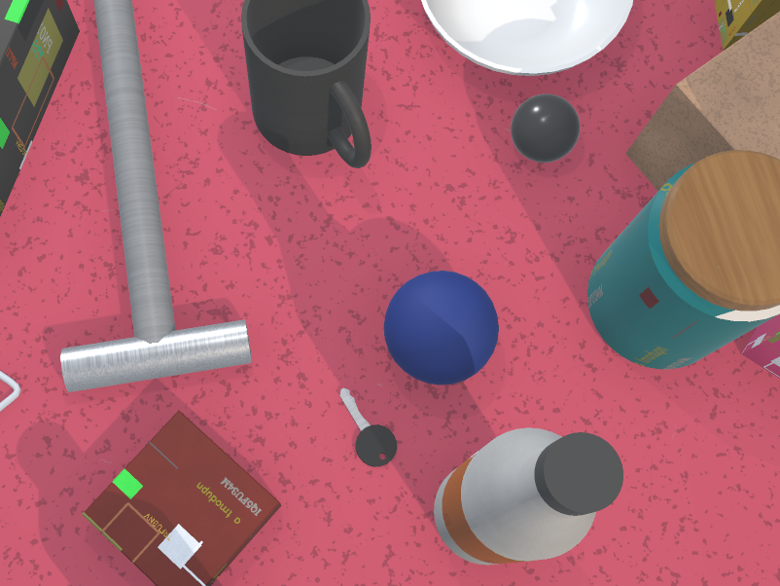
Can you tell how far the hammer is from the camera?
63.7 centimetres

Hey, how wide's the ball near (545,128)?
4.1 centimetres

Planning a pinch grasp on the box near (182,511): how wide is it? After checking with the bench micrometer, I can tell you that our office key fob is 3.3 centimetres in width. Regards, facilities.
8 centimetres

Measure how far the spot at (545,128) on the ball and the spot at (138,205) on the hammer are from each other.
25.3 centimetres

